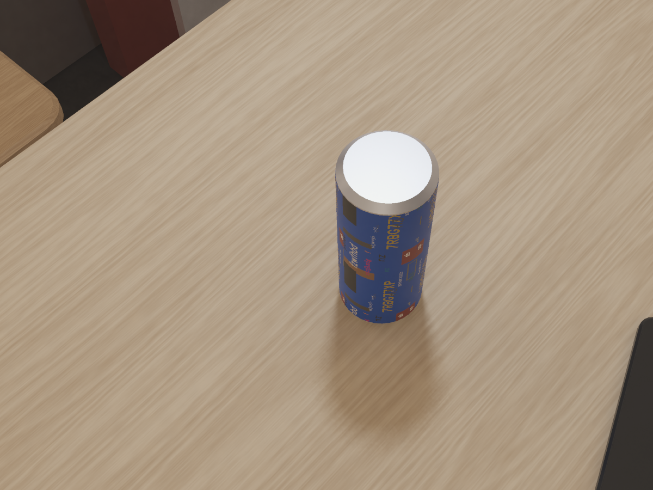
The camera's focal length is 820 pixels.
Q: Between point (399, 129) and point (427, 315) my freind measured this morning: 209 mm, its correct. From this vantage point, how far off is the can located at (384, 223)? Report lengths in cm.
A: 57.3 cm
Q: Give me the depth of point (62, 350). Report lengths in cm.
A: 71.6 cm
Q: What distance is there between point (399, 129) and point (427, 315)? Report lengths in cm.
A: 20.9 cm
